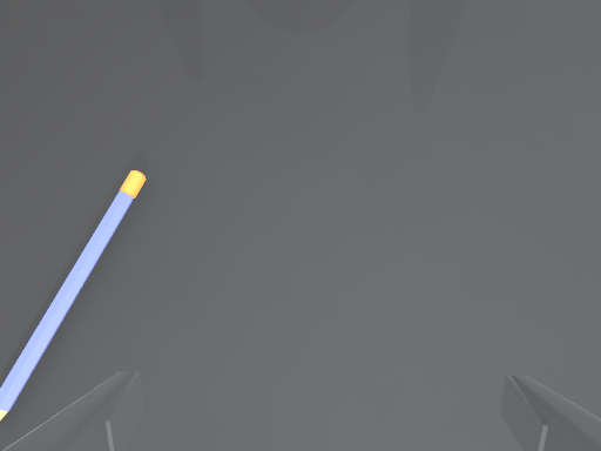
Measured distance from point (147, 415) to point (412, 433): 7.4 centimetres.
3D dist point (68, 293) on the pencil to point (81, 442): 9 centimetres.
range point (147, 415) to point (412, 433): 7.4 centimetres.
